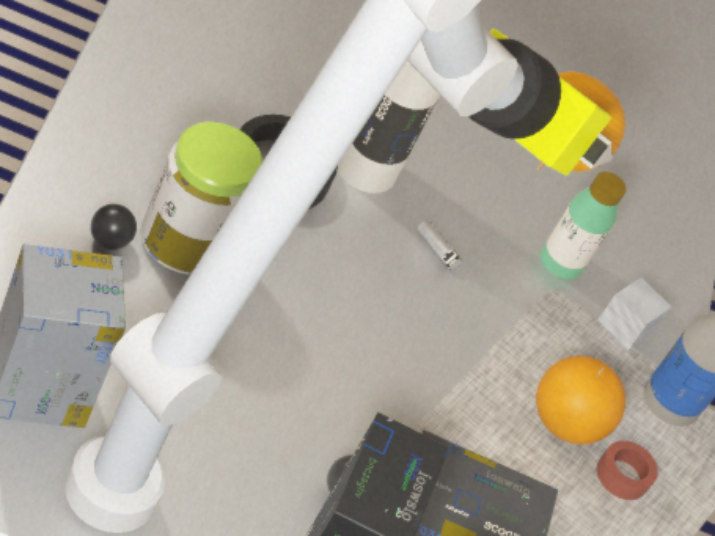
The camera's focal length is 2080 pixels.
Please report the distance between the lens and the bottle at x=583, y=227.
6 ft
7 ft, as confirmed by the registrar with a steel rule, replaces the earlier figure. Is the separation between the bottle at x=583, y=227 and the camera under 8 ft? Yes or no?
yes
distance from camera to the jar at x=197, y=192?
6 ft
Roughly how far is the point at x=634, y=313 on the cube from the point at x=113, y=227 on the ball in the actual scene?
2 ft
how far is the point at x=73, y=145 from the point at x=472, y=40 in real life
2 ft
